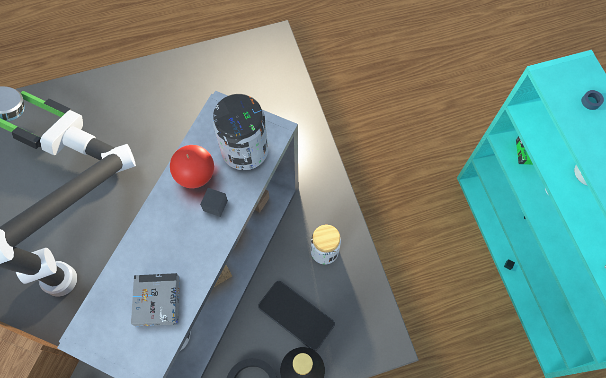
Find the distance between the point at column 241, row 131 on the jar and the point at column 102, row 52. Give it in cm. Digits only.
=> 181.6
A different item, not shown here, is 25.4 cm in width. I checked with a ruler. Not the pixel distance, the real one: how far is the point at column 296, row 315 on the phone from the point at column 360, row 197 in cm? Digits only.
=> 105.1
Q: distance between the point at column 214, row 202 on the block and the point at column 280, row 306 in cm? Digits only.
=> 35
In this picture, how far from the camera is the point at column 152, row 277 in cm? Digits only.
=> 86.6
